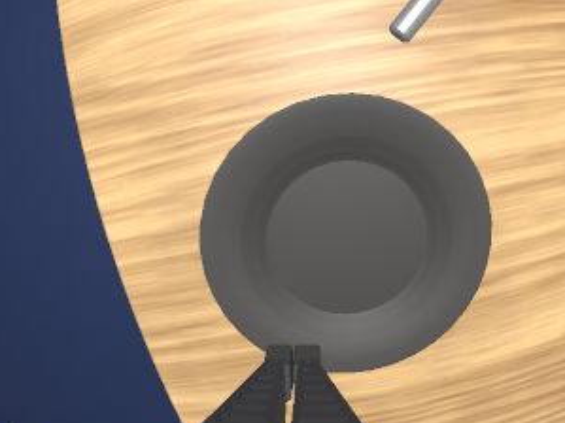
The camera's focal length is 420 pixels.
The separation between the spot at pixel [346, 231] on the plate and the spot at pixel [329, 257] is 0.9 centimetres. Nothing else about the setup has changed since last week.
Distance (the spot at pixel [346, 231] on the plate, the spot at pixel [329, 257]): 0.9 centimetres
